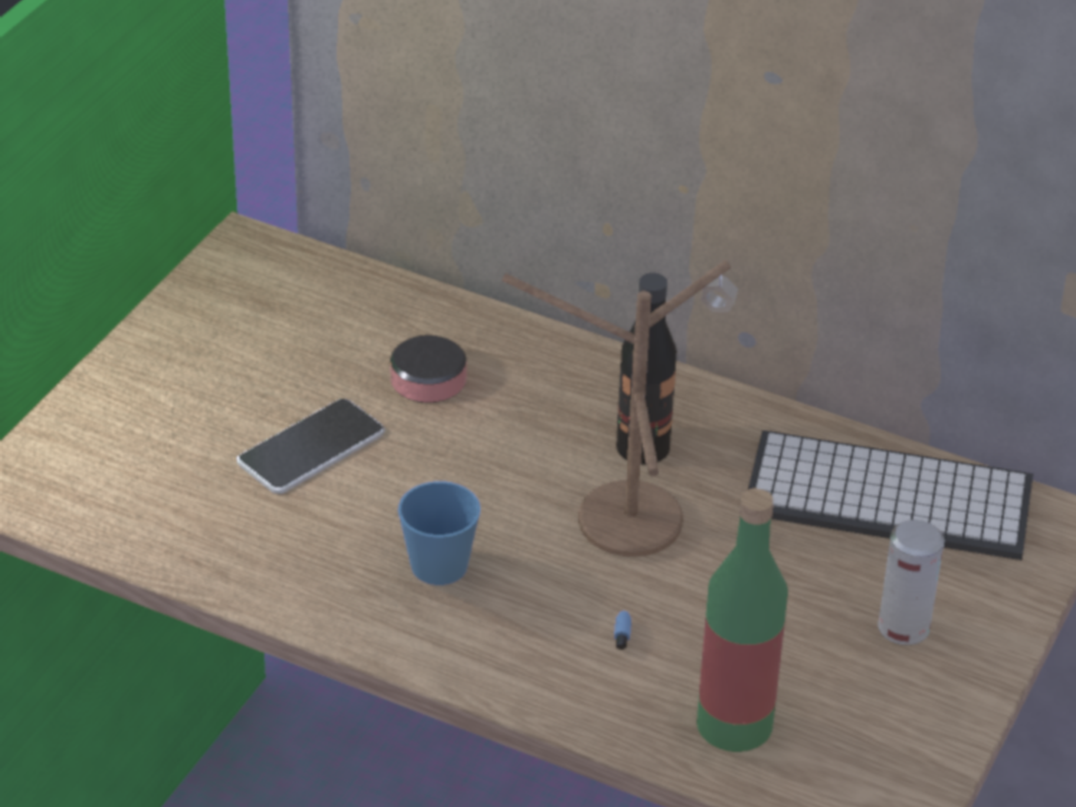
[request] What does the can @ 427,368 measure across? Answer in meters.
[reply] 0.08
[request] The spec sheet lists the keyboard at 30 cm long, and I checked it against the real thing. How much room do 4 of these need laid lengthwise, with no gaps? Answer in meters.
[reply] 1.2
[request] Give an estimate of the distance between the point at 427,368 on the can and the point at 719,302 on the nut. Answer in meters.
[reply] 0.4
